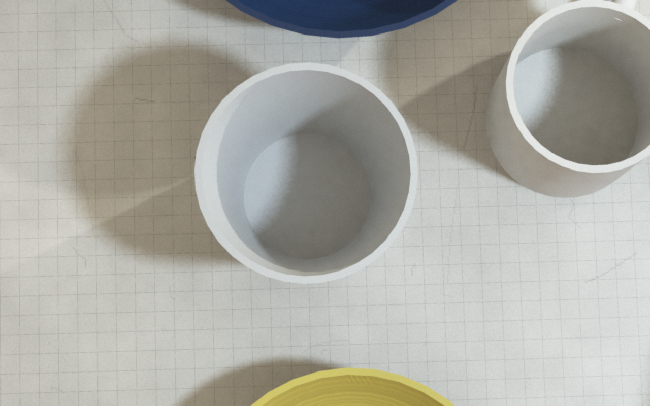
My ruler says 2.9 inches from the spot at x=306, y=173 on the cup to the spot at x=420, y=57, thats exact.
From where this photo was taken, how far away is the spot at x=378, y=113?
about 24.9 inches
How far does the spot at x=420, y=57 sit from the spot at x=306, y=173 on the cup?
2.9 inches
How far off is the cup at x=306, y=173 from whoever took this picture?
about 27.1 inches
